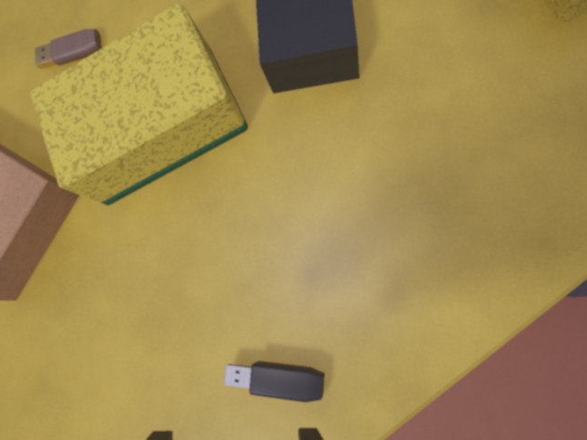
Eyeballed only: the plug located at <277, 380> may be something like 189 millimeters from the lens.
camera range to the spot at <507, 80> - 192 millimeters
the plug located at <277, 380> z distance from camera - 171 millimeters
